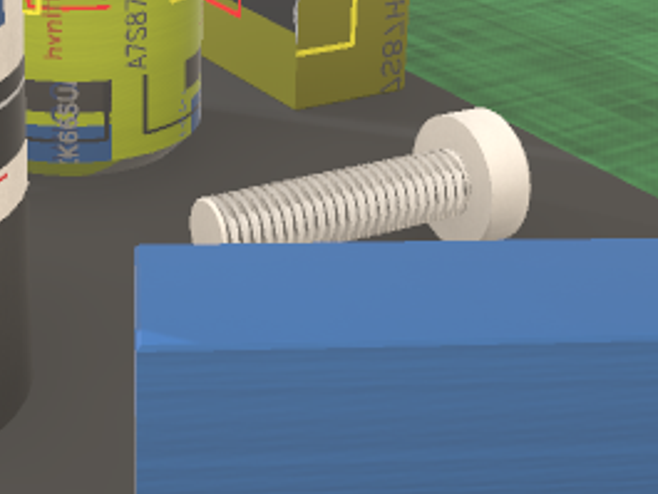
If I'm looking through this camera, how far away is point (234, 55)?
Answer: The depth is 466 mm.
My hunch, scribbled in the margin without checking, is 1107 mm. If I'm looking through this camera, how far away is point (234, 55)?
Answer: Looks like 466 mm.
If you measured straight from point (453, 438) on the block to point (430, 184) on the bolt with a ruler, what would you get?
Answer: It comes to 129 mm.
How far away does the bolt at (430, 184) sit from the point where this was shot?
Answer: Around 356 mm.
